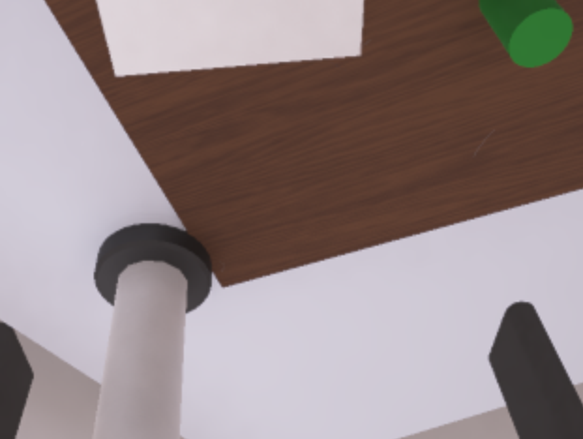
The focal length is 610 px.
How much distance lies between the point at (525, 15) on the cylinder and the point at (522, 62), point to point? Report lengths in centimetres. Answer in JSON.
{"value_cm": 2.3}

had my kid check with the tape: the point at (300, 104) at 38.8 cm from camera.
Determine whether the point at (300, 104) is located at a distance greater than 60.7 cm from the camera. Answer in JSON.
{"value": false}

